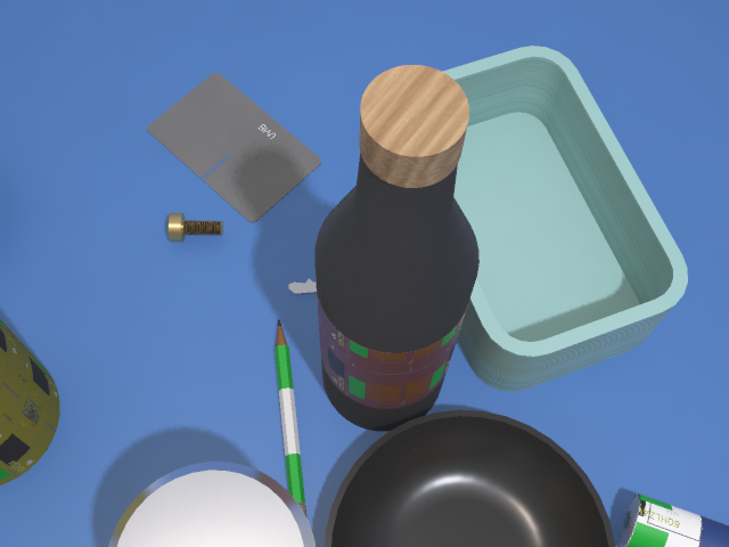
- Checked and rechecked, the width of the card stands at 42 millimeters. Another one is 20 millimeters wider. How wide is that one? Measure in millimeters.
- 62 millimeters.
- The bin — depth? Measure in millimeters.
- 396 millimeters.
